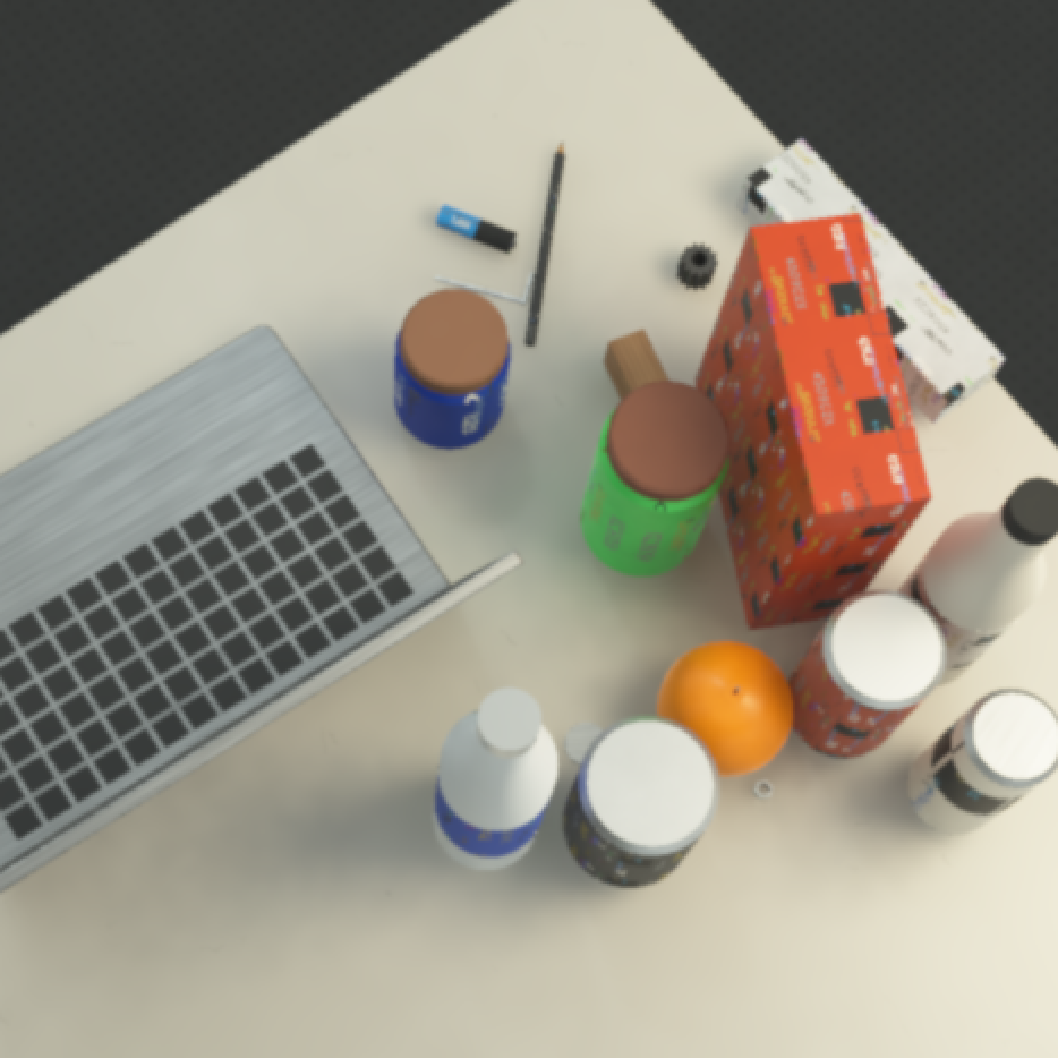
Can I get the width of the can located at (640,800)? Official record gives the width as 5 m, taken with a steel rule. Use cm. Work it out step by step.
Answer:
5 m can't be right, so I'll go by the picture.
Distance: about 111.0 cm
Opposite edges: (578, 771), (700, 832)
Size in the image = sqrt((700 - 578)^2 + (832 - 771)^2) = 136 px
Focal length: about 2140 px
Physical size = distance * size in the image / focal length = 111.0 * 136 / 2140 = 7.1 cm
